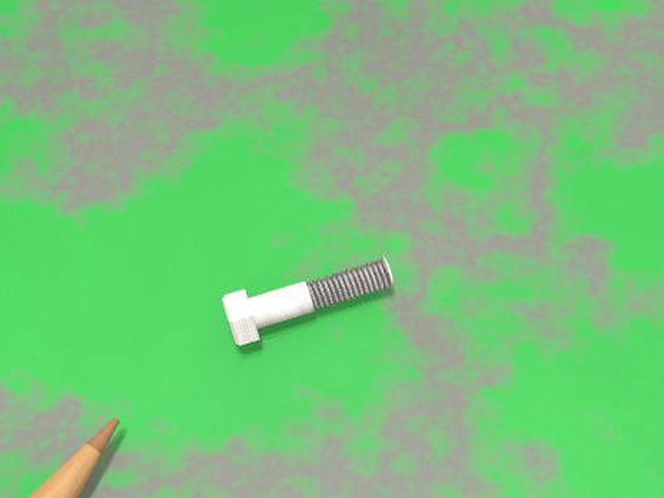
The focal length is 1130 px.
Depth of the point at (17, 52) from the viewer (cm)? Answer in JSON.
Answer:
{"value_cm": 24.5}
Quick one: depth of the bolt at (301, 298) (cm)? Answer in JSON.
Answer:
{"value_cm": 20.4}
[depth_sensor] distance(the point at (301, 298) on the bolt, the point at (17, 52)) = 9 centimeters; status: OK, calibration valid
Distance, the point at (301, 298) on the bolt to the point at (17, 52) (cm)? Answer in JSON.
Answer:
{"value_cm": 9}
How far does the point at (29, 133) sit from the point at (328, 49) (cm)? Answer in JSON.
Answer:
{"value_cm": 6.4}
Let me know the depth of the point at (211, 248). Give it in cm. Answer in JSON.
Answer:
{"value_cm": 21.8}
